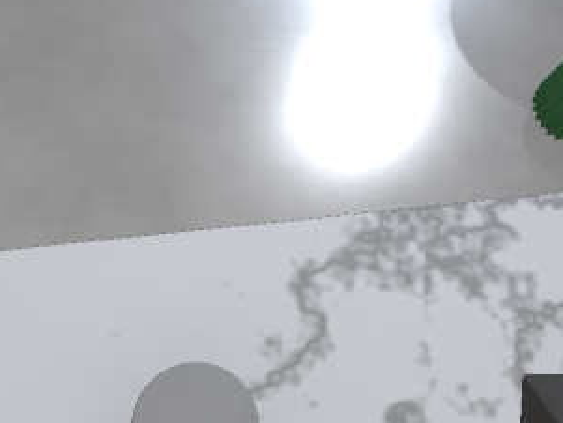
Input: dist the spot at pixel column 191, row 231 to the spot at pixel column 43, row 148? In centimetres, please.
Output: About 5.6 centimetres apart.
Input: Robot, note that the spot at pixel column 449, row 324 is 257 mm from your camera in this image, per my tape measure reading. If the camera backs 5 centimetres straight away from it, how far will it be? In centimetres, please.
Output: Going by the figure you gave, it's 30.7 centimetres.
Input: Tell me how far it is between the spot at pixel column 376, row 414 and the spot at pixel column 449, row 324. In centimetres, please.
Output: 4.2 centimetres
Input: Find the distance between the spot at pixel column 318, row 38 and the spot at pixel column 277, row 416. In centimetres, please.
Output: I get 14.3 centimetres.
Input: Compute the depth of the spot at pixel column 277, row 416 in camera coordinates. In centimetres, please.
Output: It's 23.3 centimetres away.
